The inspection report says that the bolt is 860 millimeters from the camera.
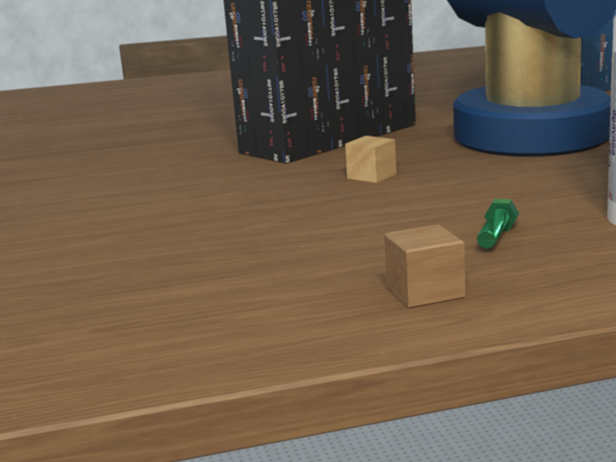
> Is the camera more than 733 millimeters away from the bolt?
Yes
